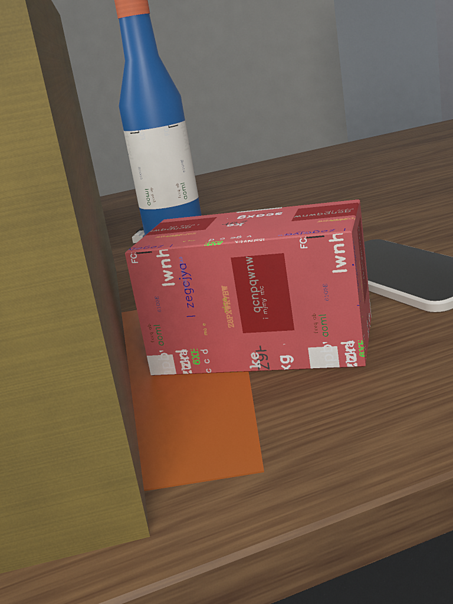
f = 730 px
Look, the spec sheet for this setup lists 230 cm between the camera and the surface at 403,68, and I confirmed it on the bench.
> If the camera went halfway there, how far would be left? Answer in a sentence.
That comes to 115 cm.
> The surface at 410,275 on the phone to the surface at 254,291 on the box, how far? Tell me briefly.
19.6 cm
